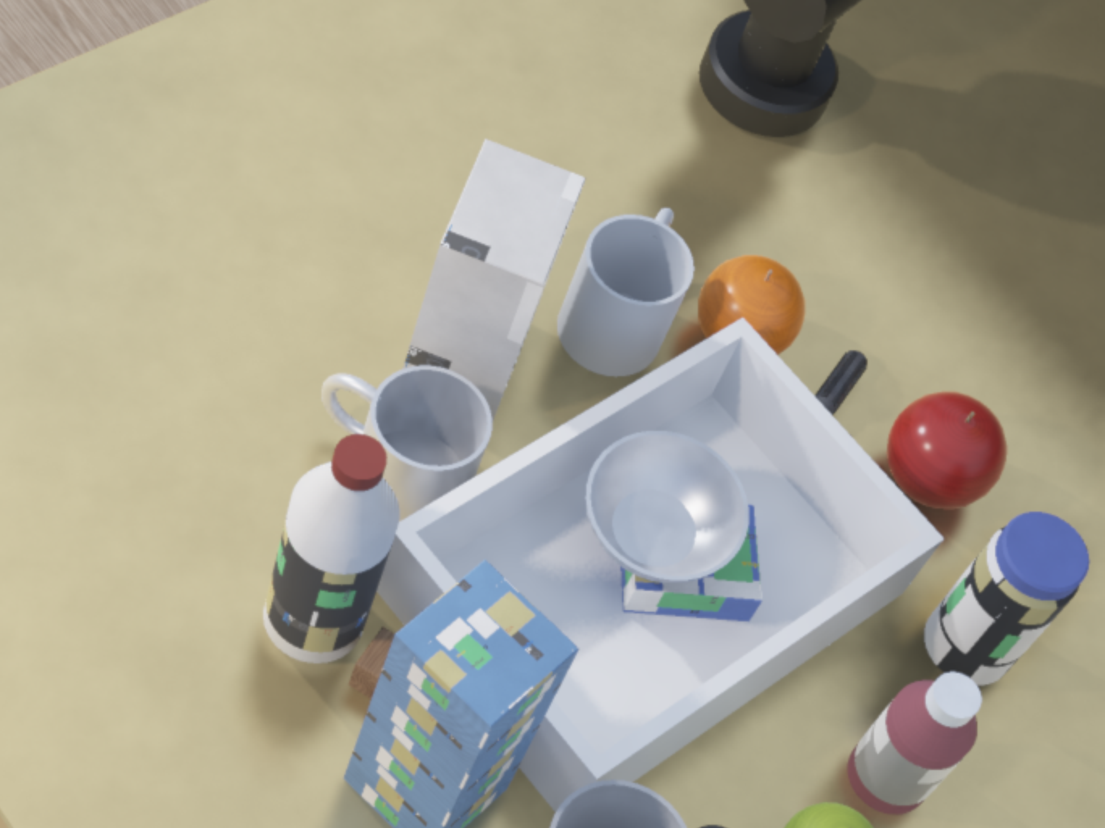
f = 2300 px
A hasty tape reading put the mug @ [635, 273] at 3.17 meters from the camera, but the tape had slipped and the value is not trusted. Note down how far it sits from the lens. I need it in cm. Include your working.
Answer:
Actual size ≈ 11.5 cm
Edges: (594, 372), (657, 214)
Apparent size = sqrt((657 - 594)^2 + (372 - 214)^2) = 170 px
Depth = focal length * actual size / apparent size = 2300 * 11.5 / 170 = 155.6 cm
